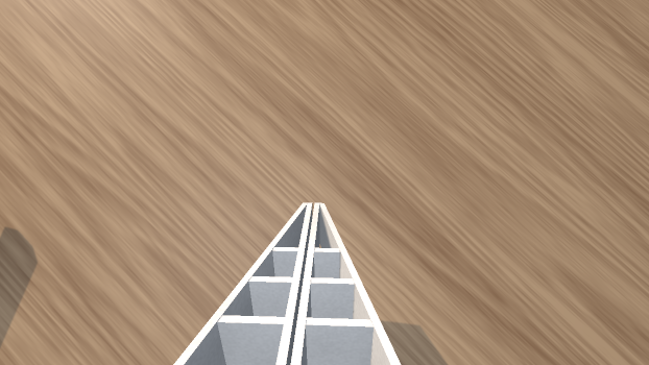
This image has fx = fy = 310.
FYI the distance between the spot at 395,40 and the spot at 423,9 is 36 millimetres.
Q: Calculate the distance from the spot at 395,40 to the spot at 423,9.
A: 36 millimetres
